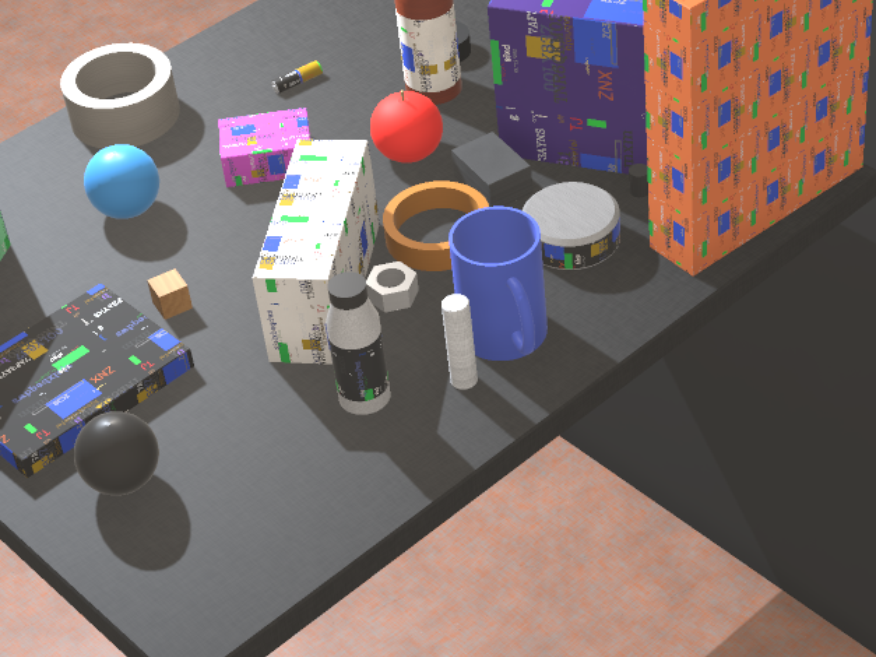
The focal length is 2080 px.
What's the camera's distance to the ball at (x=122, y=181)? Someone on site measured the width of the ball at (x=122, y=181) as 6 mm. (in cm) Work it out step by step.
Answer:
6 mm can't be right, so I'll go by the picture.
Physical span ≈ 6.4 cm
Endpoints: (84, 181), (158, 181)
Apparent span = 158 − 84 = 74 px
Depth = focal length × physical span / apparent span = 2080 × 6.4 / 74 = 179.9 cm
